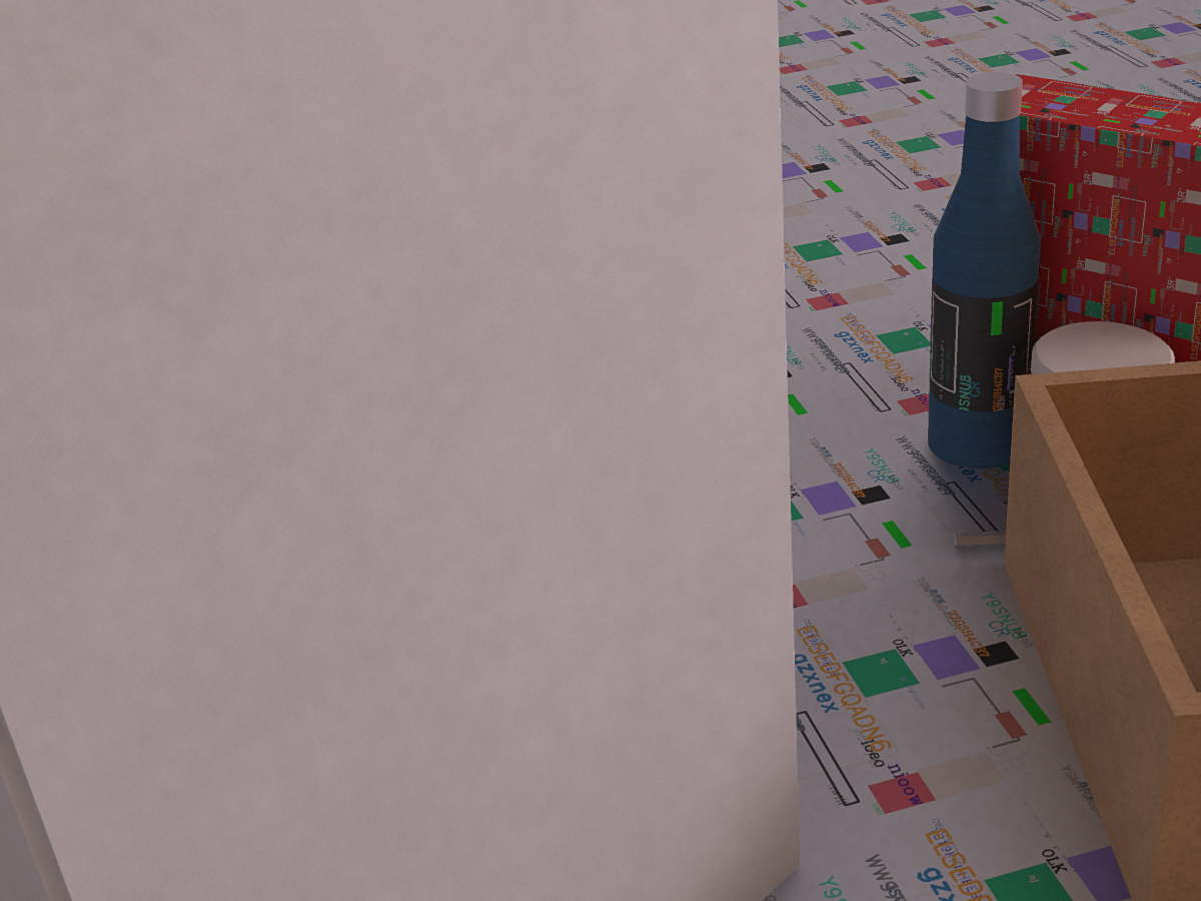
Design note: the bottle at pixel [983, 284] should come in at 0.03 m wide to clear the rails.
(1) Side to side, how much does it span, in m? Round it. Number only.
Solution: 0.06
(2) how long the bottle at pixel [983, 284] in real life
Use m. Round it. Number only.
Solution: 0.24
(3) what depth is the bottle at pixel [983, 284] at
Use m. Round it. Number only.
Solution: 0.91
